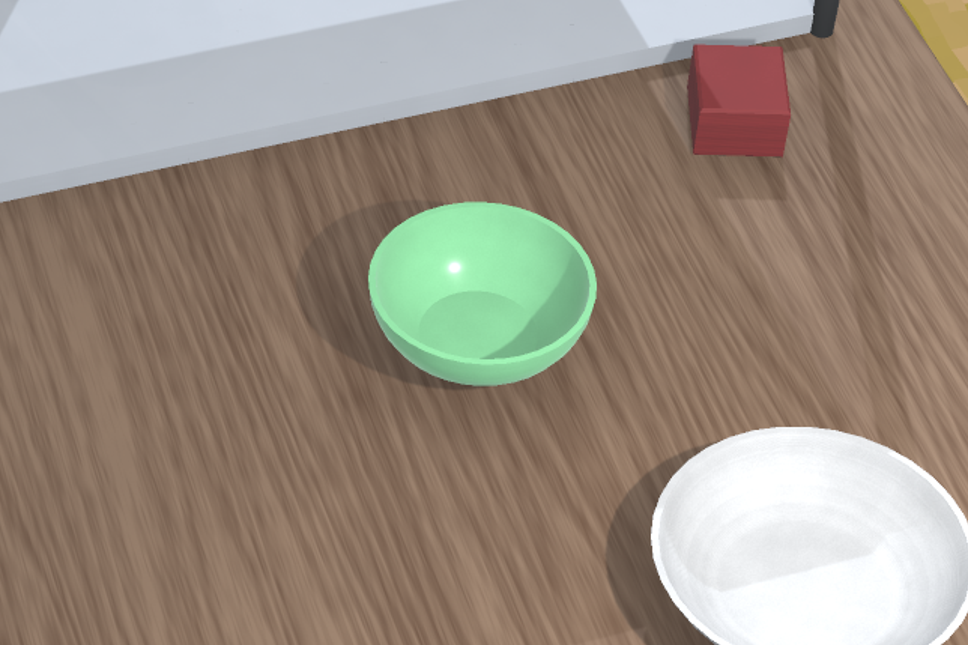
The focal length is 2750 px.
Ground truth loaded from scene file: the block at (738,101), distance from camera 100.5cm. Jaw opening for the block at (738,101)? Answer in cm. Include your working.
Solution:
Distance from the camera = 100.5 cm, as given
Opposite edges: (689, 100), (788, 100)
Size in the image = 788 - 689 = 99 px
Real size = distance from the camera · size in the image / focal length = 100.5 · 99 / 2750 = 3.6 cm
